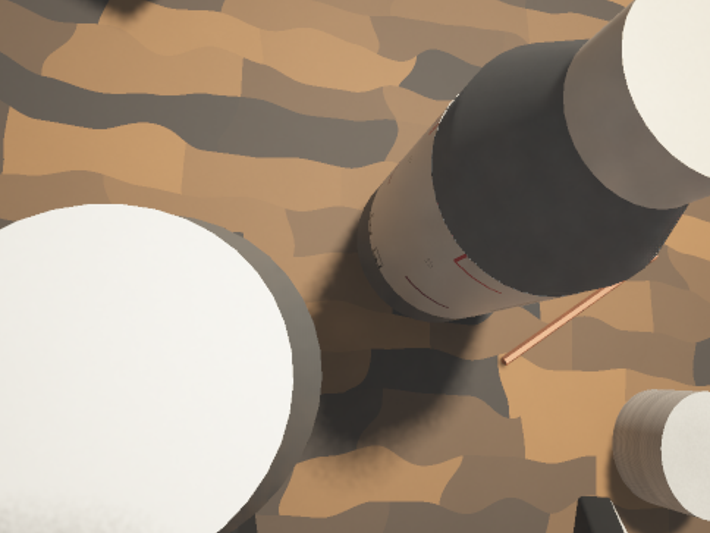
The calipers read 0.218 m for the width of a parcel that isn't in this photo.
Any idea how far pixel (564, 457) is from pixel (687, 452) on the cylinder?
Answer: 0.035 m
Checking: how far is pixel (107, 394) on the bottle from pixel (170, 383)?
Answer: 0.005 m
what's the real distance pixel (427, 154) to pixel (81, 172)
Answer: 0.098 m
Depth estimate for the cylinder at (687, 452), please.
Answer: 0.158 m
